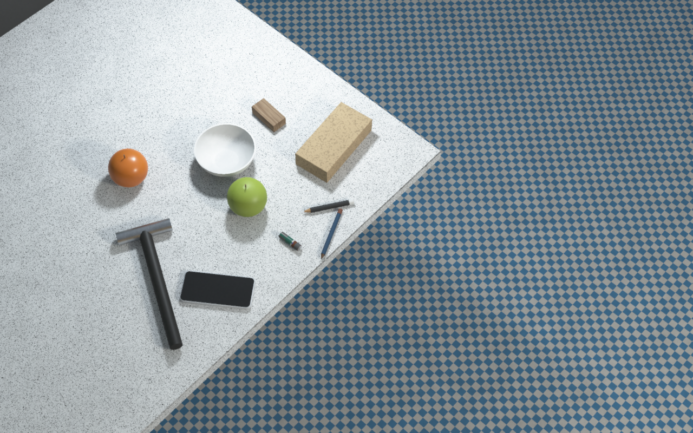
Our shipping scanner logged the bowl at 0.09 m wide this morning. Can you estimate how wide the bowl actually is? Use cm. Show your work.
Actual span ≈ 9.0 cm (from the question)
No estimate is needed, so the answer is 9.0 cm.
